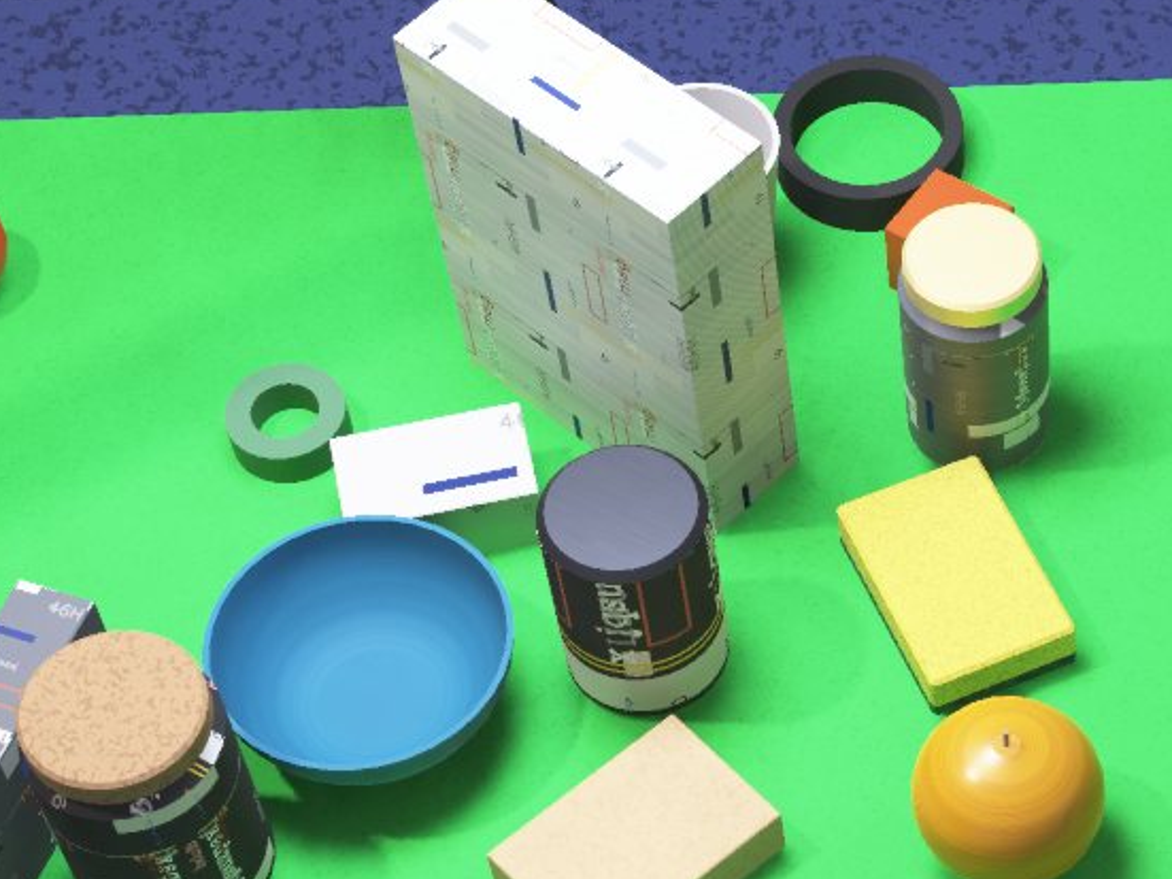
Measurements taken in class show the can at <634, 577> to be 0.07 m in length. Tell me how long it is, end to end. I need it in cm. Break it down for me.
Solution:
Real size ≈ 7.0 cm (given)
So the length is 7.0 cm.
